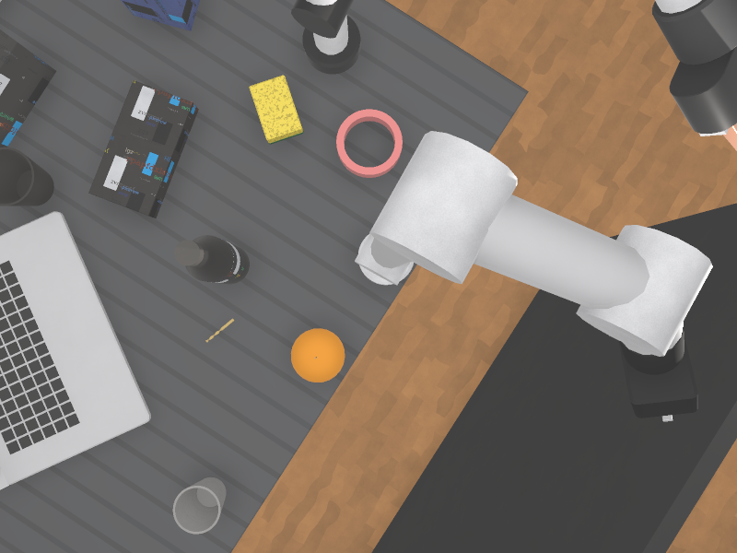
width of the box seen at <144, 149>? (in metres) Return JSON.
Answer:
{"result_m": 0.1}
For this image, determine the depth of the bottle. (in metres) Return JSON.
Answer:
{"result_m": 0.81}
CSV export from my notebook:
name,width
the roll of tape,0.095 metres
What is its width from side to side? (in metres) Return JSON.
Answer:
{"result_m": 0.095}
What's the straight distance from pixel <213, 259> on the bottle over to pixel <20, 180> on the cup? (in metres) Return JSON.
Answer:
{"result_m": 0.388}
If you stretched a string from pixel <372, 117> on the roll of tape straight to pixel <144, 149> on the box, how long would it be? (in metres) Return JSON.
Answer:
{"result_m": 0.332}
